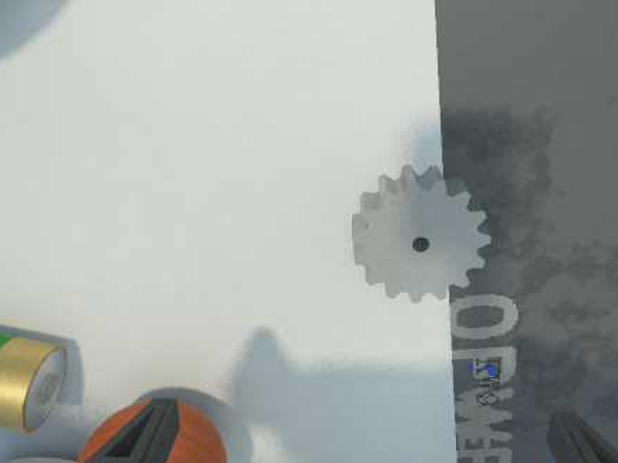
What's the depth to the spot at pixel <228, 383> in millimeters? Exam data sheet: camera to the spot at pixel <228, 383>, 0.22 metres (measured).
From what you told me, 220 millimetres.
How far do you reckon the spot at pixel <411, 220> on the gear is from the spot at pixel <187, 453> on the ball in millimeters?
114 millimetres
